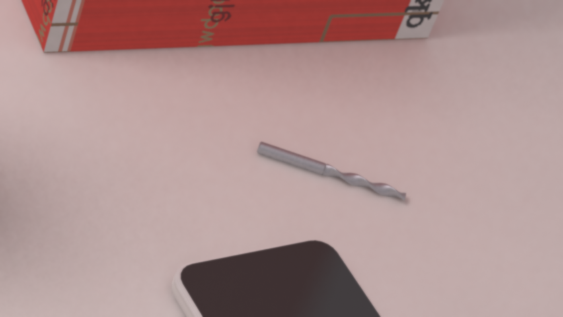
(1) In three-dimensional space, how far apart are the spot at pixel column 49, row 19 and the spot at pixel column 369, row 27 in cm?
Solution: 16 cm.
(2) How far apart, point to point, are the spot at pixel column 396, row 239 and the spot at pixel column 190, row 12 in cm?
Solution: 13.8 cm.
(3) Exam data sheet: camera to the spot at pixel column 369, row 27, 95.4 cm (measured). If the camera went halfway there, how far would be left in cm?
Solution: 47.7 cm.
